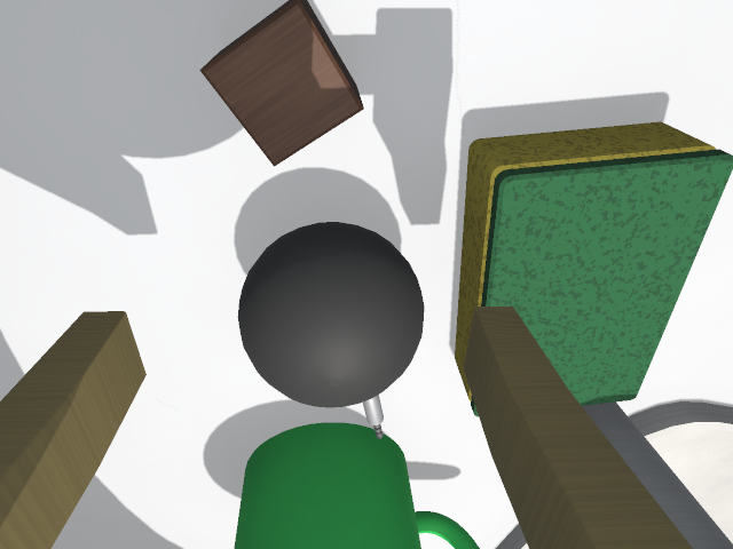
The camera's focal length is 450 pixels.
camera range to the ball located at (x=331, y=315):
113 mm
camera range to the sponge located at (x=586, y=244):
130 mm
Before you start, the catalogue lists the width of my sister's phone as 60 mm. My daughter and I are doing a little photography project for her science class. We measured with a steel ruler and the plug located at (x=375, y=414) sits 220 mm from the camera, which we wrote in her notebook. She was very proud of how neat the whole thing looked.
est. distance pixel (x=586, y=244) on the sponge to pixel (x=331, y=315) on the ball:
83 mm
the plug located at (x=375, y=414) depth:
220 mm
